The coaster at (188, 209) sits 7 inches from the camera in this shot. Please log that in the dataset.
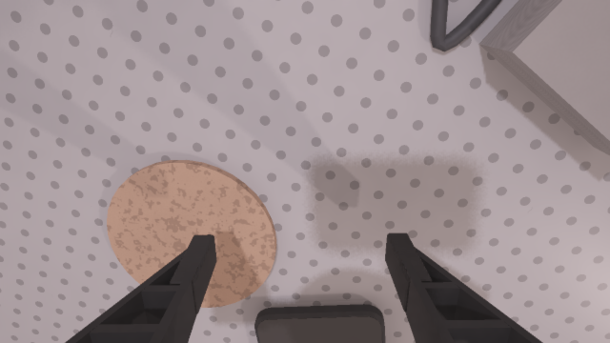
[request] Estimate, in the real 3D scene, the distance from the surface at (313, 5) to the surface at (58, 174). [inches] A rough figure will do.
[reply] 6 inches
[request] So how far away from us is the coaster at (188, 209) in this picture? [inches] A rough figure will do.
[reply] 7 inches
